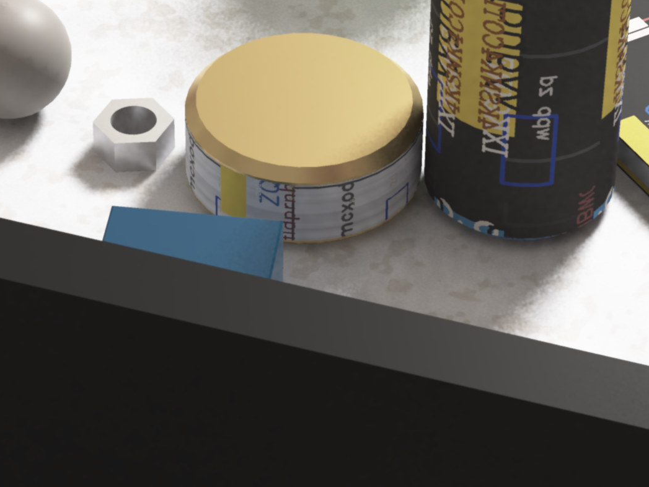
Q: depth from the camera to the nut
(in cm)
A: 118
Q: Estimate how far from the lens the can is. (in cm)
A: 114.7
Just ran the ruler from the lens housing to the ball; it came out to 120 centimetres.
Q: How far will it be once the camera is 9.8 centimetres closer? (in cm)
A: 110.2
